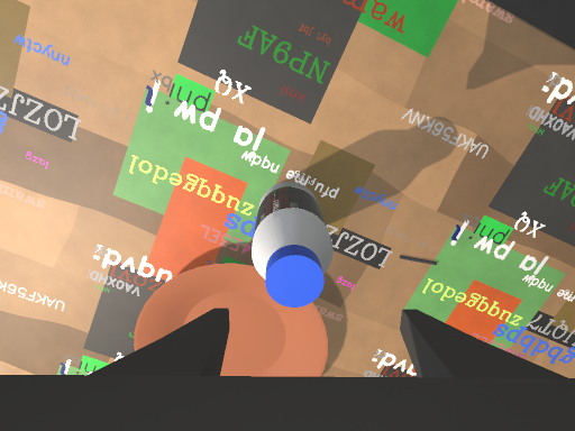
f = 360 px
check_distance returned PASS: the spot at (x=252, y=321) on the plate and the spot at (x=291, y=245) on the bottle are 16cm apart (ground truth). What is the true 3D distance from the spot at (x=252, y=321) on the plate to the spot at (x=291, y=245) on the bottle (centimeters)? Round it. 16
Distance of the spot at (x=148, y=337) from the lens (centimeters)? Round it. 32
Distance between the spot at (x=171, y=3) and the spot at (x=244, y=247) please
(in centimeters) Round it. 19
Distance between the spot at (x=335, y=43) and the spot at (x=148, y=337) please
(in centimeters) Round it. 28
